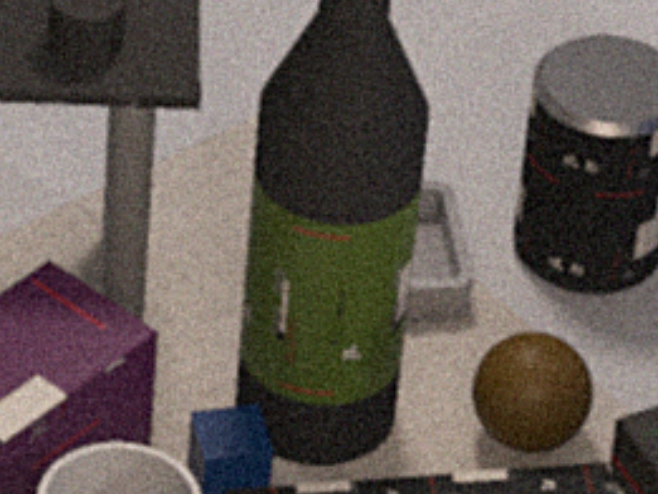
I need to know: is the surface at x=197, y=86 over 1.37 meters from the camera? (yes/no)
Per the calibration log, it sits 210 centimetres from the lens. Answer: Yes
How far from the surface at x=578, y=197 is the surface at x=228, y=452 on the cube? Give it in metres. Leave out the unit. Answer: 0.23
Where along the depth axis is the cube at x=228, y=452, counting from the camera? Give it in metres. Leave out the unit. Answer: 2.13
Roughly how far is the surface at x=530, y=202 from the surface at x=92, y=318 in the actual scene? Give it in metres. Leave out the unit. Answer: 0.25
